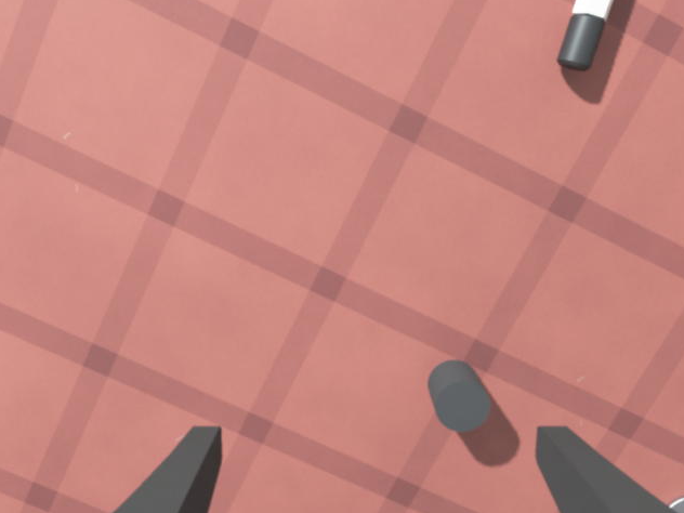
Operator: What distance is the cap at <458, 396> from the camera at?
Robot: 19.8cm
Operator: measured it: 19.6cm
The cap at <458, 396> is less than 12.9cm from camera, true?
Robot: no
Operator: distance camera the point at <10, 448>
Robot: 21.8cm
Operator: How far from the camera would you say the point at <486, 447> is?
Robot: 21.9cm
